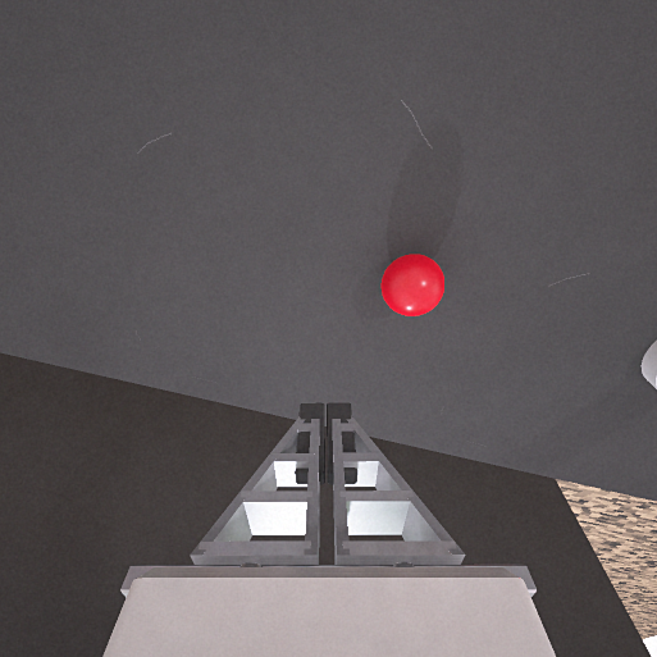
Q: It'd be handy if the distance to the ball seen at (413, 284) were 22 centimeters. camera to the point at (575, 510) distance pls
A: 199.8 centimeters
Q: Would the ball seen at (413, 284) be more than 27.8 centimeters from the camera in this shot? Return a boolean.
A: False
